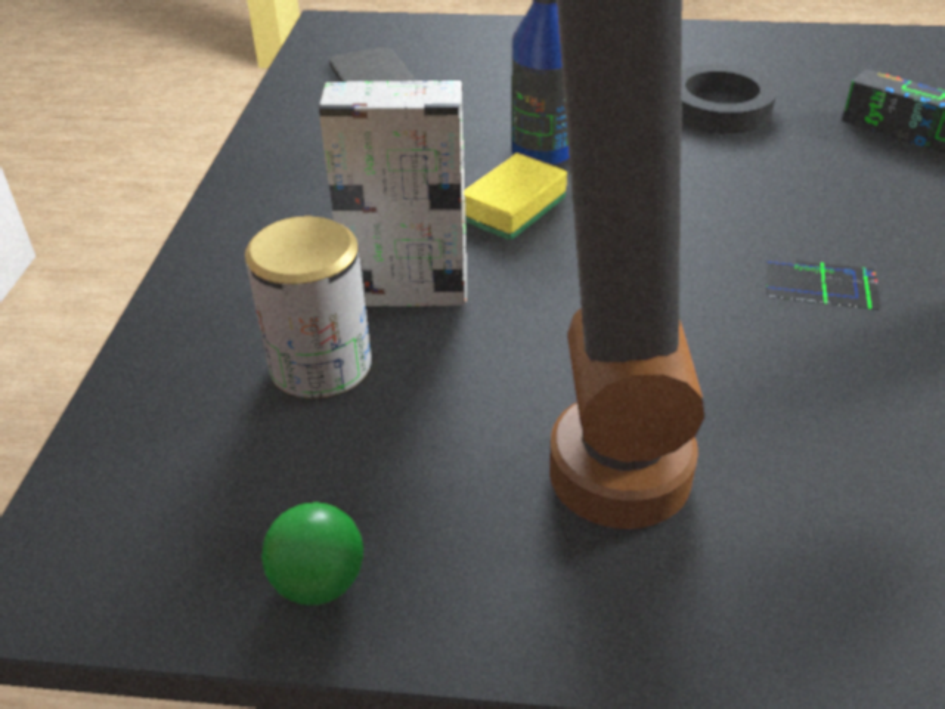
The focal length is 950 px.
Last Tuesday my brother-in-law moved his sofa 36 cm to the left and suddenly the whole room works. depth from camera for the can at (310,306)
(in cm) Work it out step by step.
Real size ≈ 7.1 cm
Edges: (258, 317), (363, 296)
Apparent size = √((363 - 258)² + (317 - 296)²) = 107 px
Distance from the camera = focal length · real size / apparent size = 950 · 7.1 / 107 = 63.0 cm
